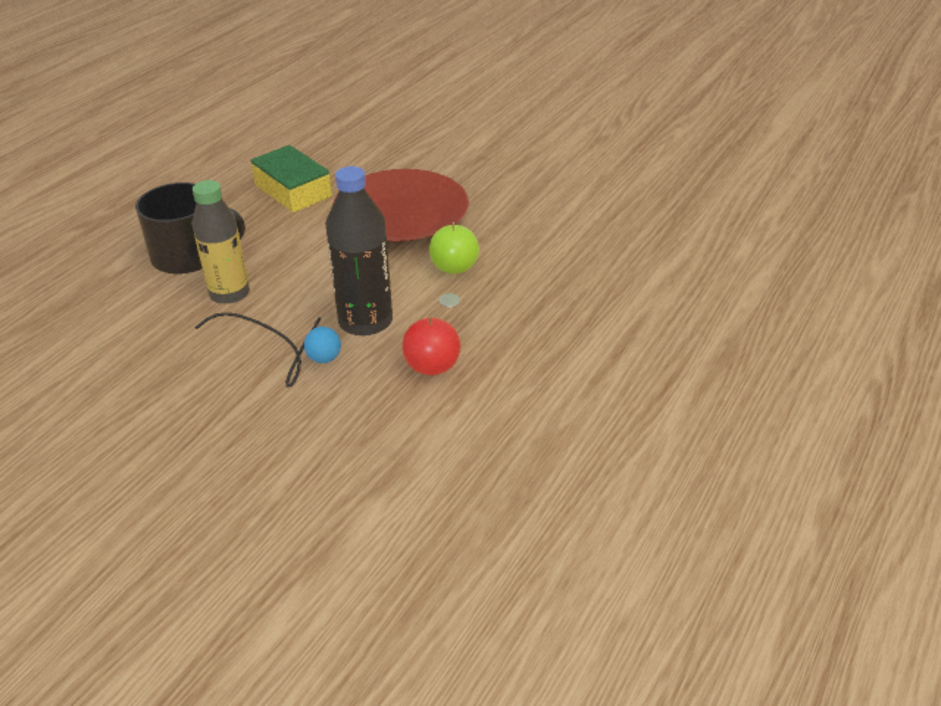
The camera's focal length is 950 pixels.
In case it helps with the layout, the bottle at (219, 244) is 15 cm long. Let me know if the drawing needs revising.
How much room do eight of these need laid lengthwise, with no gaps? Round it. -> 120 cm
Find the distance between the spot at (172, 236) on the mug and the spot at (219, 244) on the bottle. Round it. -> 10 cm
